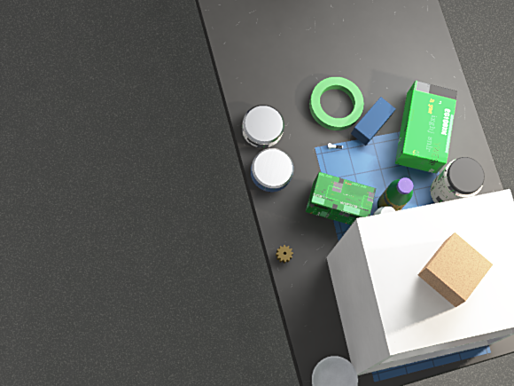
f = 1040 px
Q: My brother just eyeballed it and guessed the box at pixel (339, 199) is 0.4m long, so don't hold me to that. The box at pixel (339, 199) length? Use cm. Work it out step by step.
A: Depth: about 205.3 cm
Edge pixels: (311, 191), (371, 208)
Size in the image = sqrt((371 - 311)^2 + (208 - 191)^2) = 62 px
True size = depth * size in the image / focal length = 205.3 * 62 / 1040 = 12.2 cm
